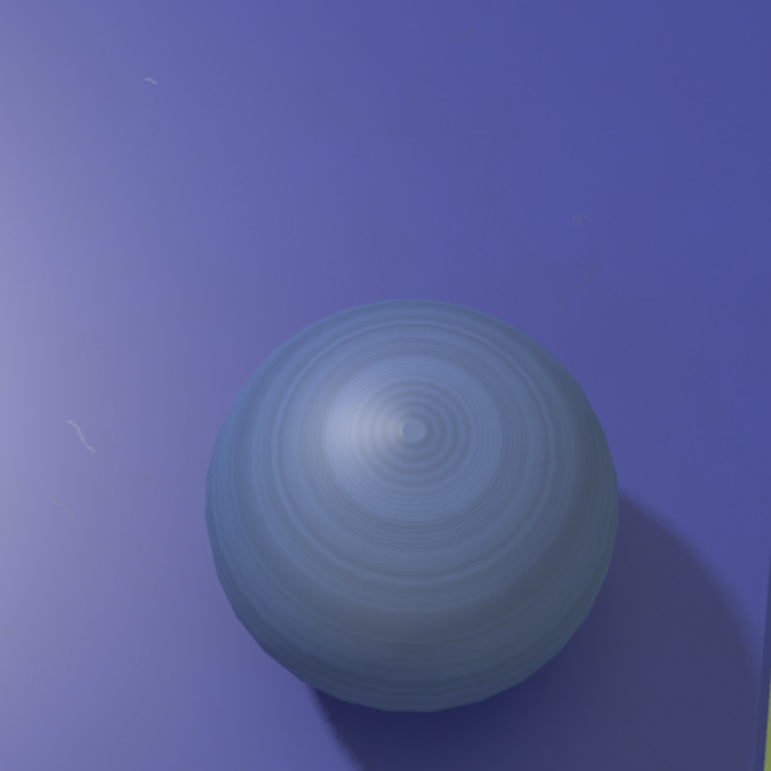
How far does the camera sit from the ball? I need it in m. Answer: 0.319 m.
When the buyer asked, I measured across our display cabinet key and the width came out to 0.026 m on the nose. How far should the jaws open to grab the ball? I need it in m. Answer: 0.064 m.
